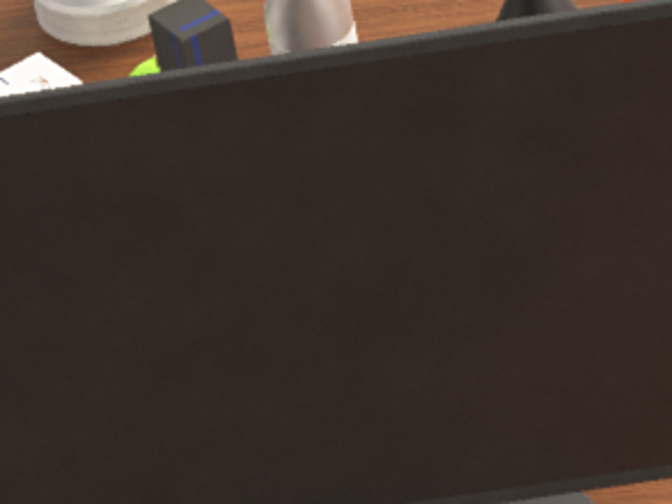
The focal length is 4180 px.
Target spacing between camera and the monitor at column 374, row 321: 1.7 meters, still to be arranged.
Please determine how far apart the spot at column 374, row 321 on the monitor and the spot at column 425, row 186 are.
approx. 0.1 meters
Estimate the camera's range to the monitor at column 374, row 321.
approx. 2.41 meters
